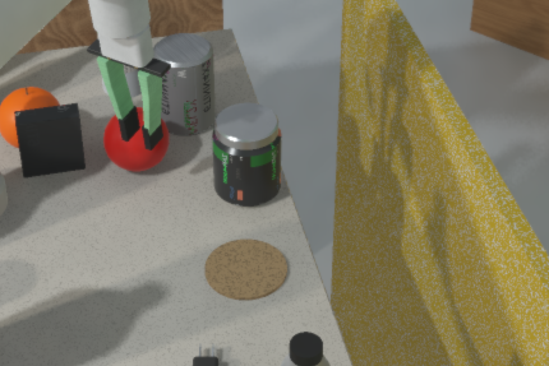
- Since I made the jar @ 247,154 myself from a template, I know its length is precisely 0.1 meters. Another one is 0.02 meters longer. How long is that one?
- 0.12 meters
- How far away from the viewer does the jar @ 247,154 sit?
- Approximately 1.12 meters
